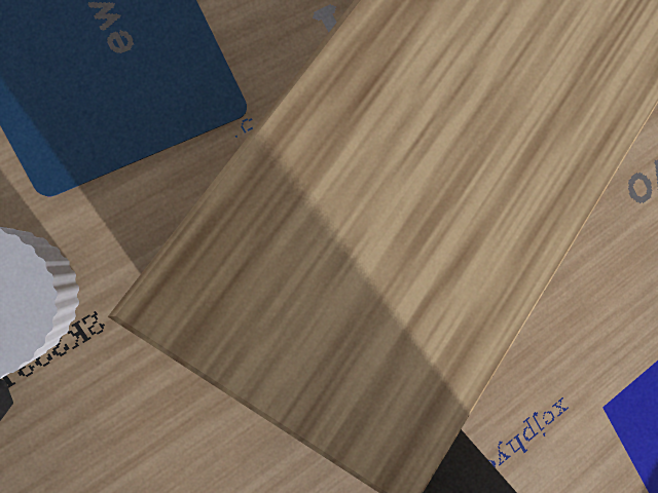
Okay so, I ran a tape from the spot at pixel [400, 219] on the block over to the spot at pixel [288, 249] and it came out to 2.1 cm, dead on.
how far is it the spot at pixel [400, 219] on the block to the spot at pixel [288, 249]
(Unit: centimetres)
2.1 cm, going by the figure you gave.

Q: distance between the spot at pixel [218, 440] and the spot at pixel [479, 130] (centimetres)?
It comes to 11.2 cm.

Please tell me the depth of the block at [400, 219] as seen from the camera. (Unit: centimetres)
Depth: 8.6 cm.

